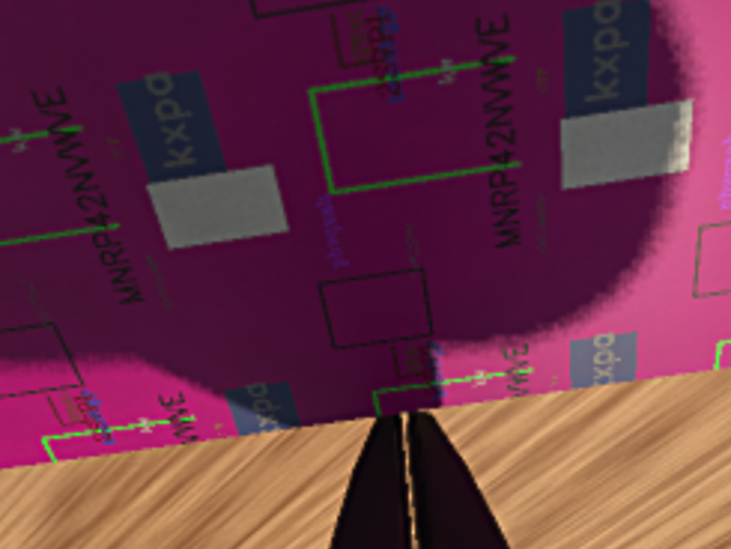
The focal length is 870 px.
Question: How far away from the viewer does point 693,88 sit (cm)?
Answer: 10.4 cm

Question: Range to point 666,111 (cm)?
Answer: 10.6 cm

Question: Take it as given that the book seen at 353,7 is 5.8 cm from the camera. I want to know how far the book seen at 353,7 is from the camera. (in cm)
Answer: 5.8 cm

